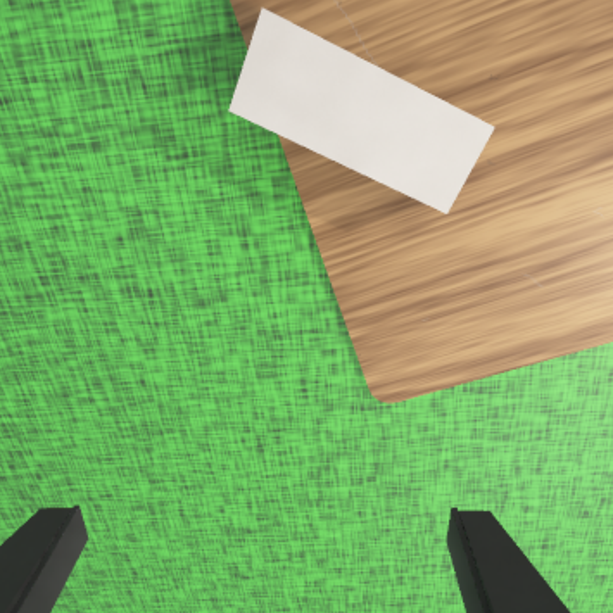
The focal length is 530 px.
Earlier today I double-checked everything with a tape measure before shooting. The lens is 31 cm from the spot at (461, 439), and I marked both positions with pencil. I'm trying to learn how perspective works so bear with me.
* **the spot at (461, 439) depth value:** 31 cm.
